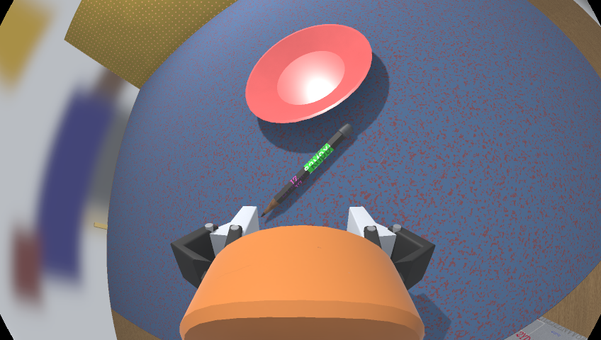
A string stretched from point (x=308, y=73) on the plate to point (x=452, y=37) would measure 18.3 centimeters.
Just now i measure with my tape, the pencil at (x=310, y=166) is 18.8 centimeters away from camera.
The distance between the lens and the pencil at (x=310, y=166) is 18.8 centimeters.
